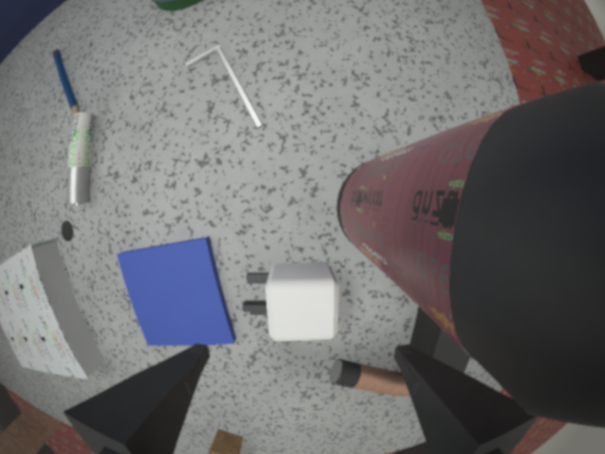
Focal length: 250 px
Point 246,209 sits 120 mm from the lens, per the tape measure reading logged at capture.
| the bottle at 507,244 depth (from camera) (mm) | 18 |
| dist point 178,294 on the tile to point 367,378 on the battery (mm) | 114 |
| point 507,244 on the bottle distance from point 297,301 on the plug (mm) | 84 |
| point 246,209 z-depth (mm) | 120 |
